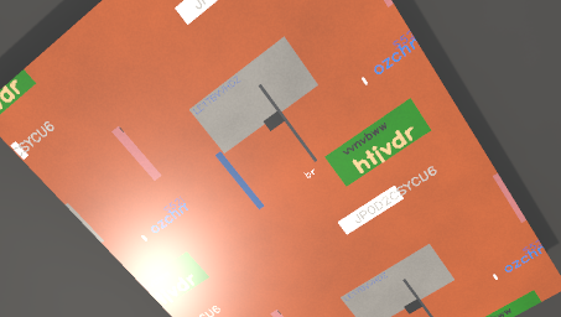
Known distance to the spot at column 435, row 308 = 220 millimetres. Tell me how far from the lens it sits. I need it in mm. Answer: 220 millimetres
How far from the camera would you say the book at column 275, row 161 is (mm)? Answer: 193 millimetres
